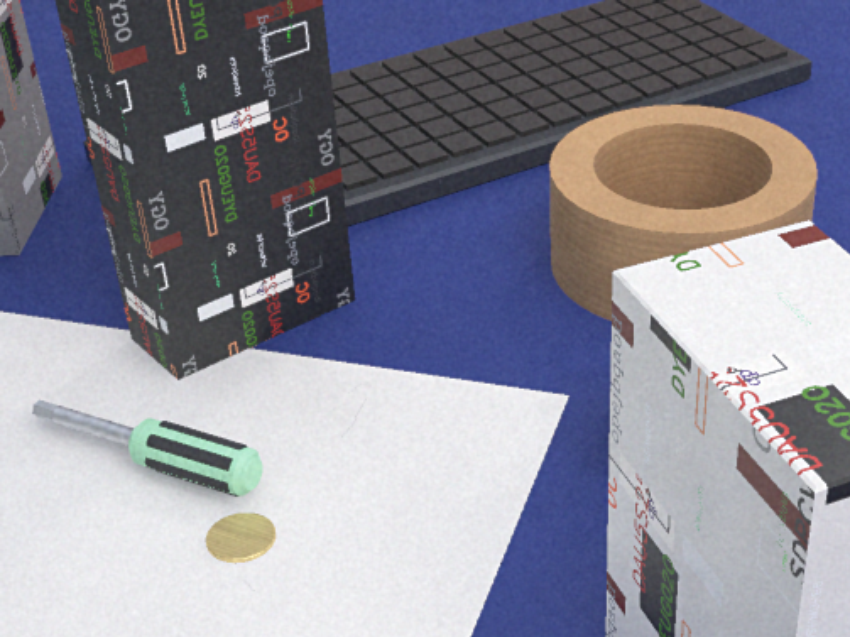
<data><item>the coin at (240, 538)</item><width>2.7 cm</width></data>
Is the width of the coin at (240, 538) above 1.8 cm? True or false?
True.
